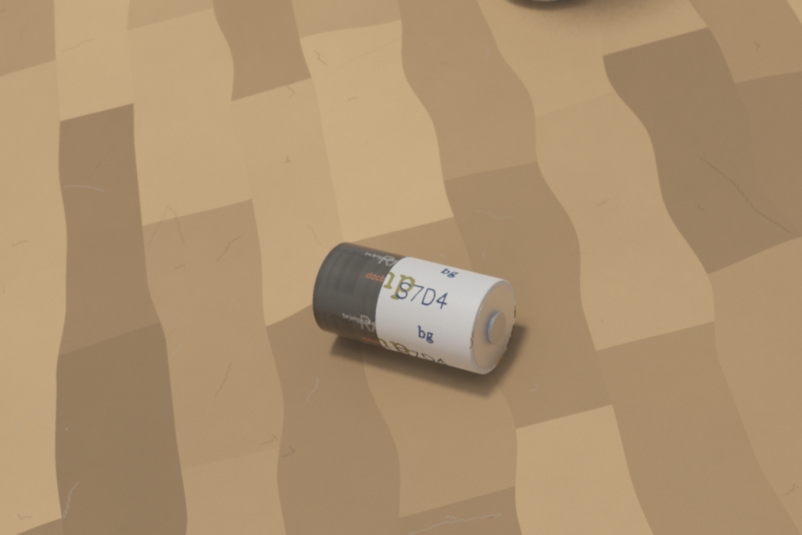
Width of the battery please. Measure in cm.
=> 2.5 cm
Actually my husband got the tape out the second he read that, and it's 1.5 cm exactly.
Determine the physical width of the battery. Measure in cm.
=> 1.5 cm
